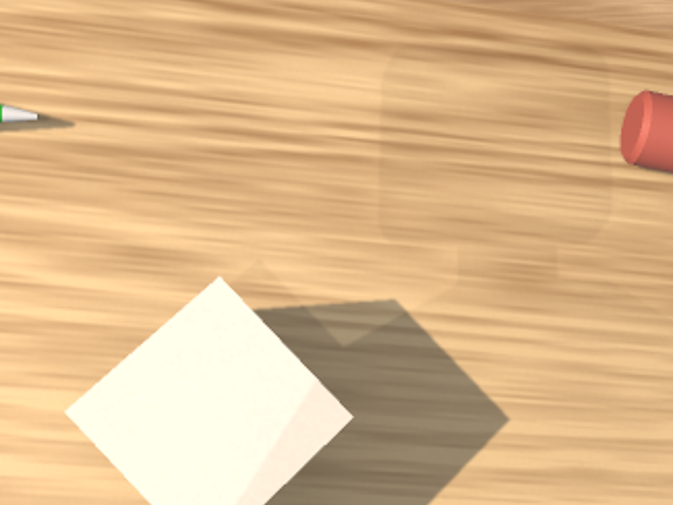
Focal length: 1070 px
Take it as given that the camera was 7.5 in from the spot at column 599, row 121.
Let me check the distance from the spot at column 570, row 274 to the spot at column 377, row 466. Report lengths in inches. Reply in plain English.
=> Taking depth into account, the spot at column 570, row 274 and the spot at column 377, row 466 are 1.8 in apart.
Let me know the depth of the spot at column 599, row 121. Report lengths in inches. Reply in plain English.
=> Measured from the camera, the spot at column 599, row 121 is 7.5 in away.
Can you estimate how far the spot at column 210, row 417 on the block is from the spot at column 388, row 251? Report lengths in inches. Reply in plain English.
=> The segment joining the spot at column 210, row 417 on the block and the spot at column 388, row 251 has a length of 1.9 in.
